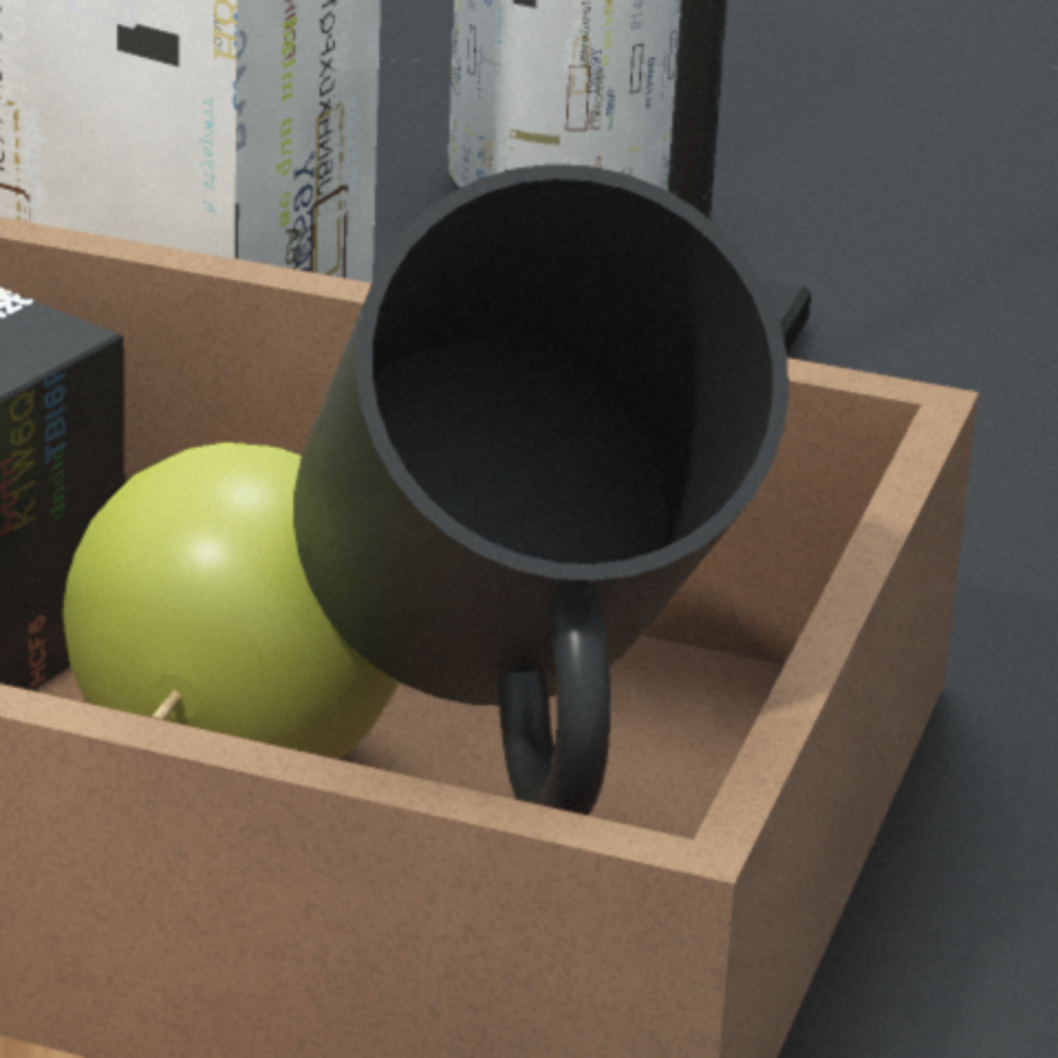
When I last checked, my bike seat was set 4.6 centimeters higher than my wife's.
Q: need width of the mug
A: My estimate is 7.5 centimeters.
